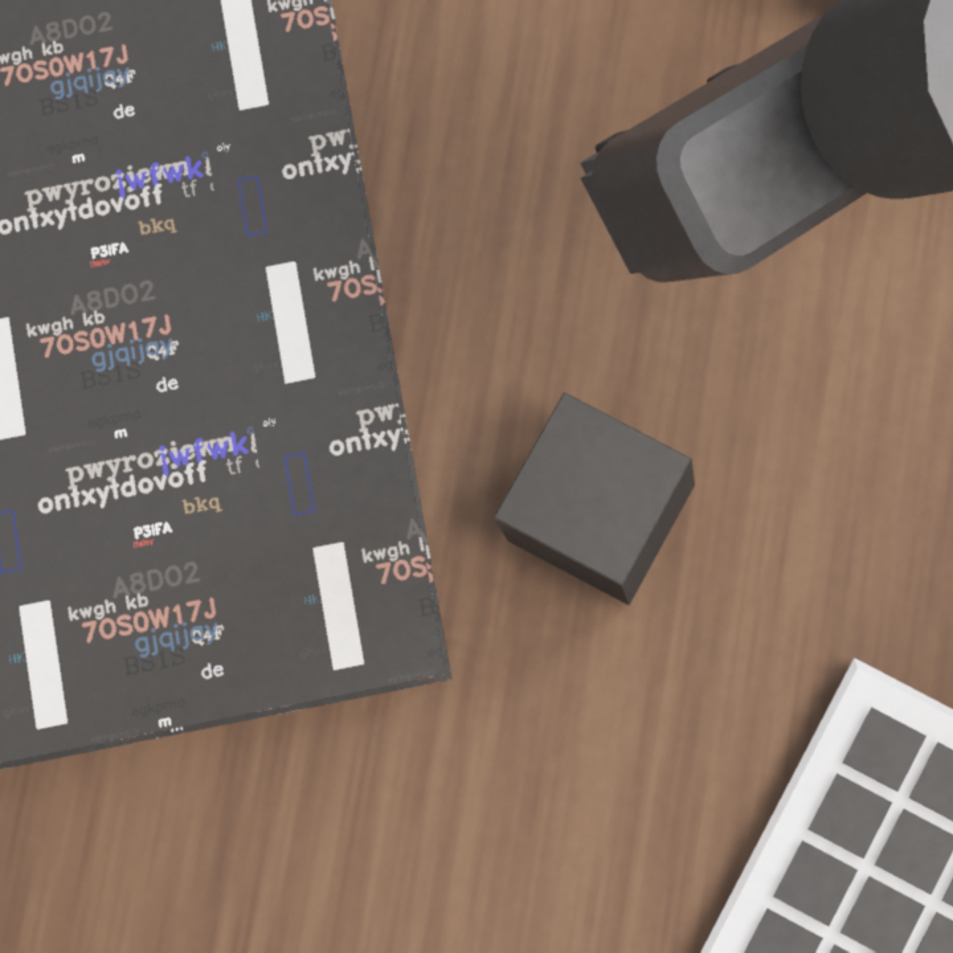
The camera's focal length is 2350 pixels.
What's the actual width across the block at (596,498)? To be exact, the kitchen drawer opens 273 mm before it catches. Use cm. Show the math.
Distance from the camera ≈ 59.5 cm
Edges: (526, 460), (667, 536)
Apparent span = √((667 - 526)² + (536 - 460)²) = 160 px
Real span = distance from the camera × apparent span / focal length = 59.5 × 160 / 2350 = 4.1 cm
